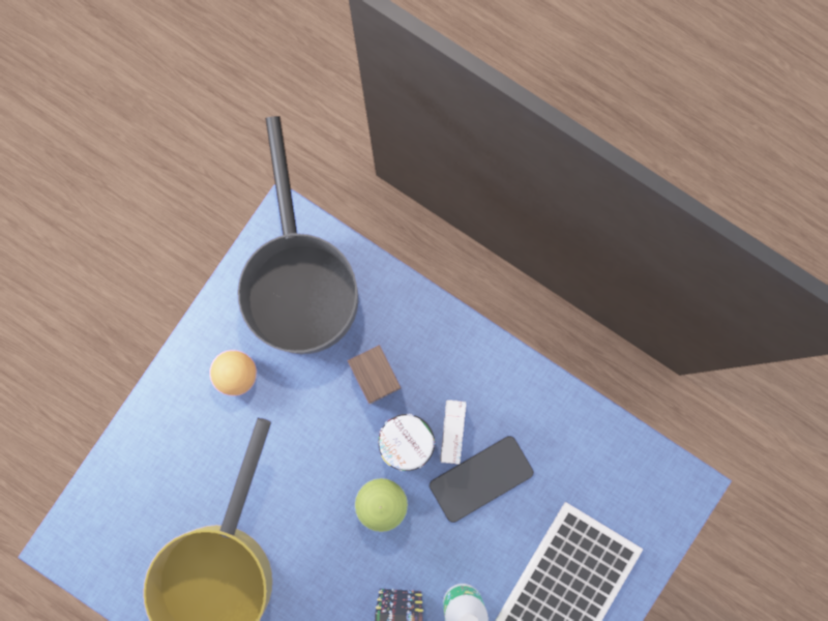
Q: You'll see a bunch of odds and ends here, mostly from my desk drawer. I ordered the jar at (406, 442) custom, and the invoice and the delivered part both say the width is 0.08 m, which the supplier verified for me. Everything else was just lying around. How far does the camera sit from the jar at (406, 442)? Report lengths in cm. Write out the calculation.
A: Real size ~ 8.0 cm (as stated)
Opposite edges: (378, 442), (434, 442)
Size in pixels = 434 - 378 = 56 px
Focal length ~ 1160 px
Distance from the camera = focal length * real size / size in pixels = 1160 * 8.0 / 56 = 165.7 cm
